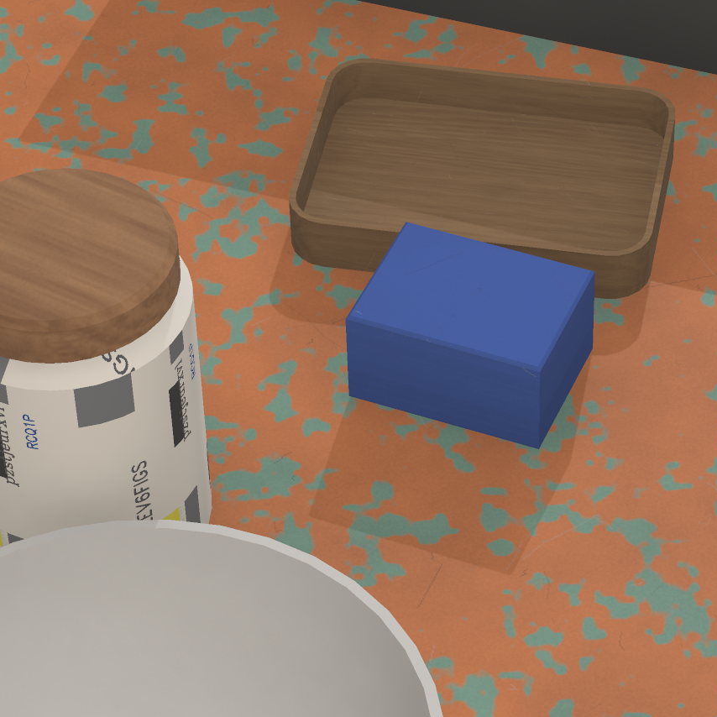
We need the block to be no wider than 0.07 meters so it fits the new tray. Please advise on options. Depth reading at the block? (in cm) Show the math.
Physical size: about 7.0 cm
Endpoints: (356, 301), (582, 365)
Apparent size = sqrt((582 - 356)^2 + (365 - 301)^2) = 235 px
Focal length: about 3160 px
Distance from the camera = focal length * physical size / apparent size = 3160 * 7.0 / 235 = 94.1 cm
